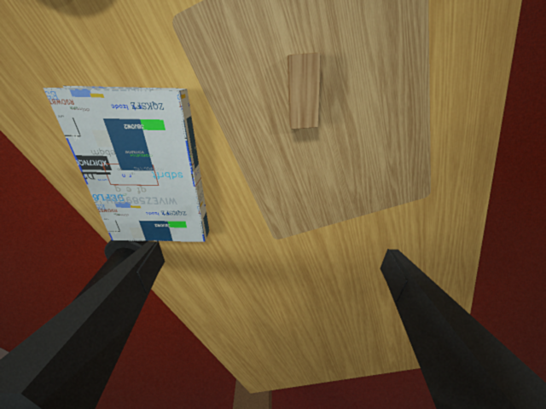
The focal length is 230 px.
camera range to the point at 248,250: 45.9 centimetres
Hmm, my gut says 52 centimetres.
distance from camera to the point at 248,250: 45.9 centimetres
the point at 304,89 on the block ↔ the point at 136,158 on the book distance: 24.9 centimetres
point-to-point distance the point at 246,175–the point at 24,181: 150 centimetres
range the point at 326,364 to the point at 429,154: 67.4 centimetres
